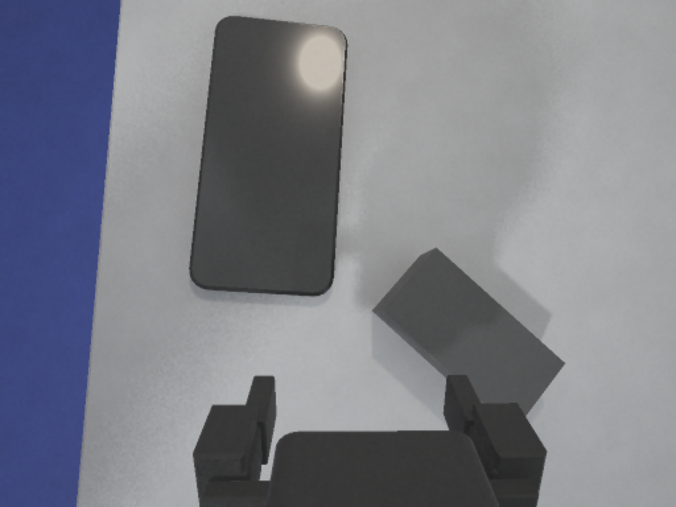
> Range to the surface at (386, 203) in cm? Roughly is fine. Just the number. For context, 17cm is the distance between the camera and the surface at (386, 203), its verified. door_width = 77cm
17
